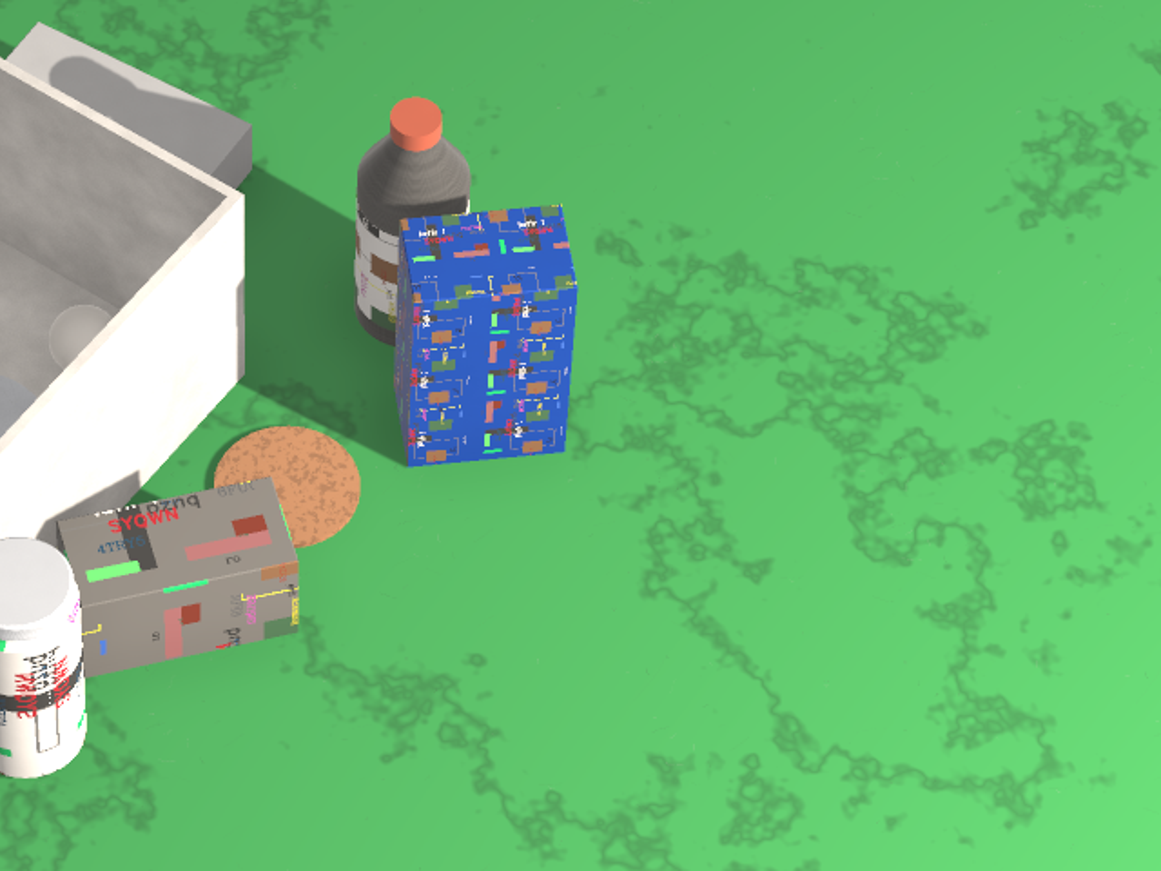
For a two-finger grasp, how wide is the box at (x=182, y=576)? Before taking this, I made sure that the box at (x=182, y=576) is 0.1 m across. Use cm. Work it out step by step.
Physical size ≈ 10.0 cm, as given
So the width is 10.0 cm.
